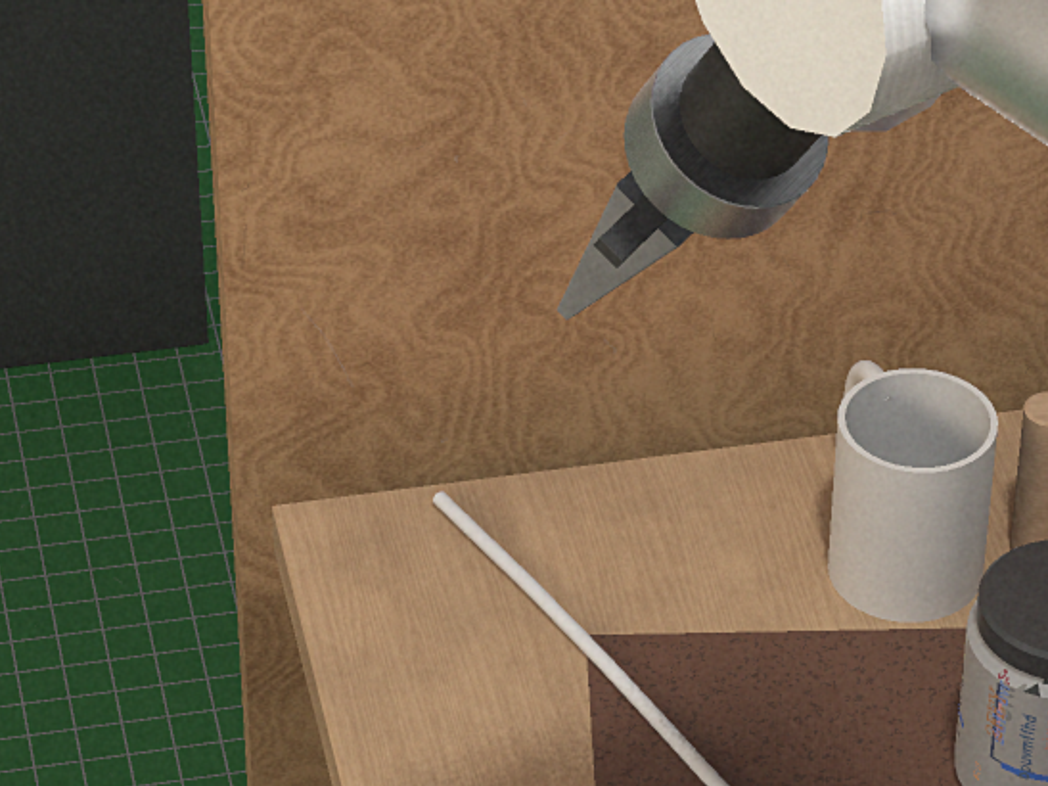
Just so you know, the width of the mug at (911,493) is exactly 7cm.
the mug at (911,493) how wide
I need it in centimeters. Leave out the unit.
7

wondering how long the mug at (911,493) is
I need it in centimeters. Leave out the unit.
11

